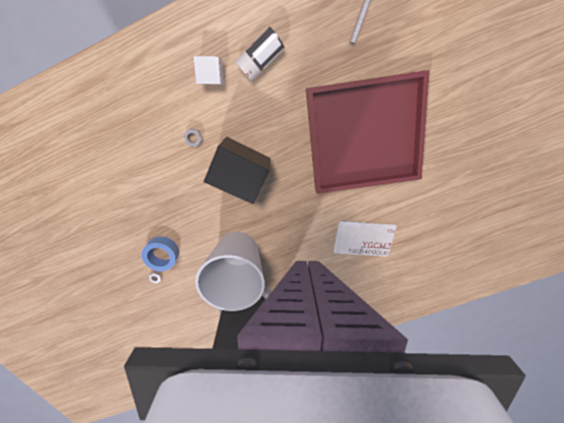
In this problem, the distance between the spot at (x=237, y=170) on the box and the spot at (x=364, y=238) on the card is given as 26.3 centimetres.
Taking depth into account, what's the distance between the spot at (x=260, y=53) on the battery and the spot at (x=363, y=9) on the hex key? approximately 14.2 centimetres
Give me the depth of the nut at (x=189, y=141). approximately 41.2 centimetres
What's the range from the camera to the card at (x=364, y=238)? approximately 49.6 centimetres
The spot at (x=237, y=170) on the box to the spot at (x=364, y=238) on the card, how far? 26.3 centimetres
